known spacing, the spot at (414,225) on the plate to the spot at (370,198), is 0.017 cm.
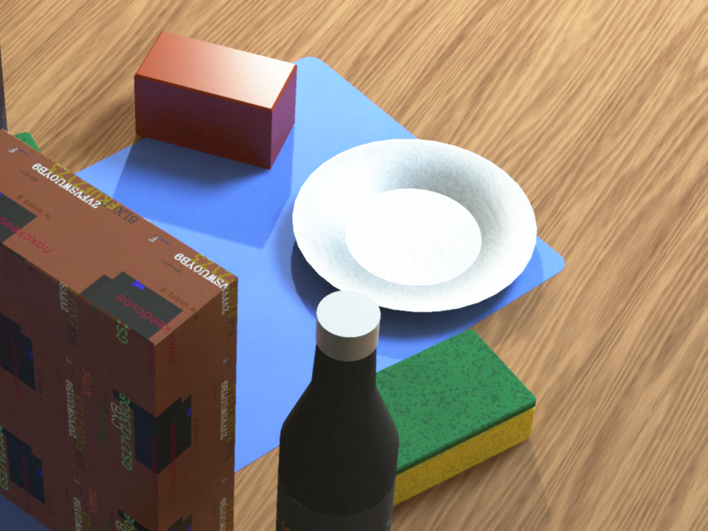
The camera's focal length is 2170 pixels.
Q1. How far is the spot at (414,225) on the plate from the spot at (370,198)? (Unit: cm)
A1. Roughly 3.7 cm. The 0.017 cm figure must have the wrong number or unit.

